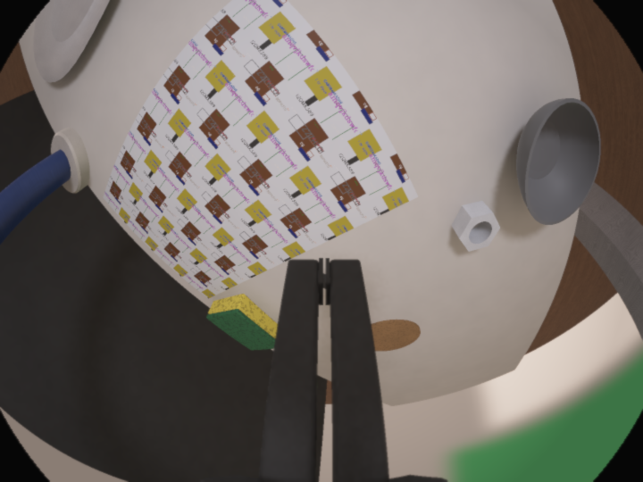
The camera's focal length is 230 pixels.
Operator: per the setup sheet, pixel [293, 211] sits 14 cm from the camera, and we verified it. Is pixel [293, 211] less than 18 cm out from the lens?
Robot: yes
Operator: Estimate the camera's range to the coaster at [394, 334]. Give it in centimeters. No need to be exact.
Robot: ~22 cm
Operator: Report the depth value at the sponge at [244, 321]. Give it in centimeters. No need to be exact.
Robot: ~19 cm
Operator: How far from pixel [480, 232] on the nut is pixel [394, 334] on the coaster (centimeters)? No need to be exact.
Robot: ~15 cm
